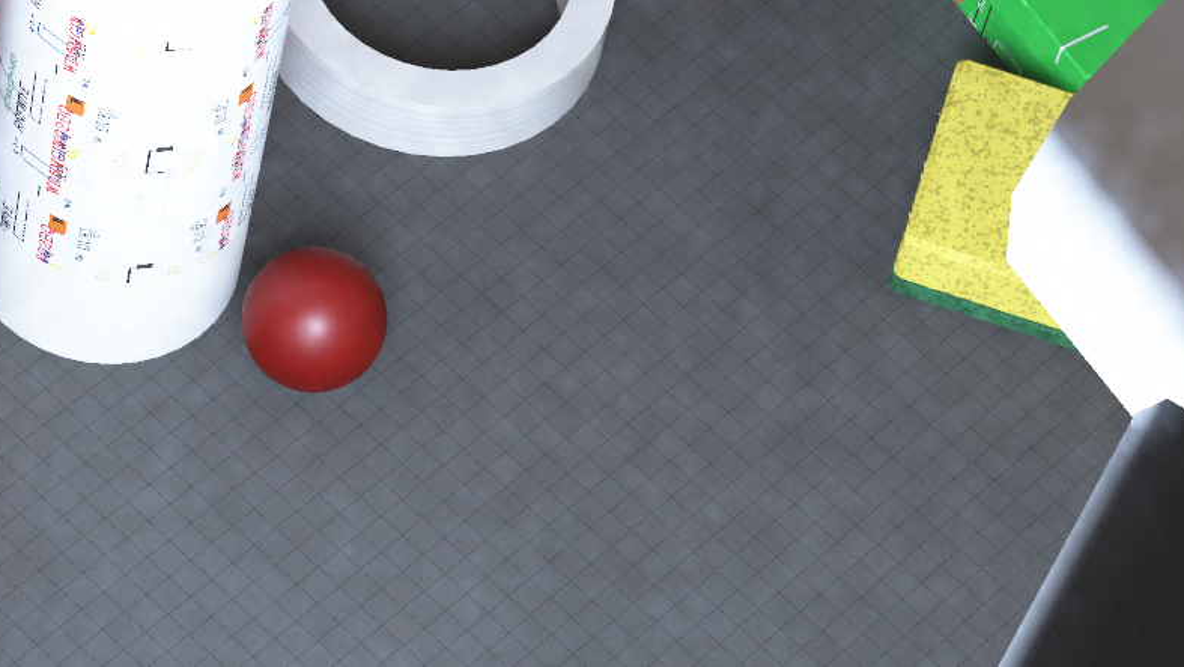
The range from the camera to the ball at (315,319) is 1.58 meters.
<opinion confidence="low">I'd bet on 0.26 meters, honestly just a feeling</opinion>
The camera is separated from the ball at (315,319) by 1.58 meters.
